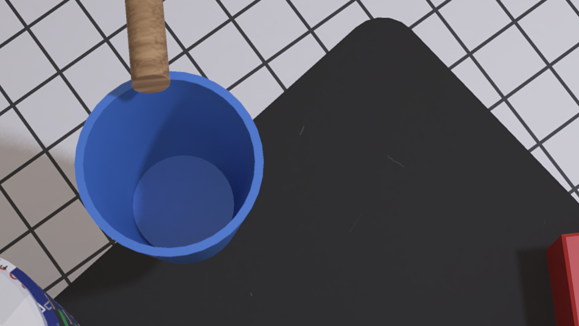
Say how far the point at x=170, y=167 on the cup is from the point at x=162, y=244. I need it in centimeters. 3.1 cm or so.
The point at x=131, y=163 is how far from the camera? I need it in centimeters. About 68 cm.
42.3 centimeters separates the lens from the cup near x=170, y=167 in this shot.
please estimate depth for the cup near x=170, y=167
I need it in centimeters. It's 42.3 cm away.
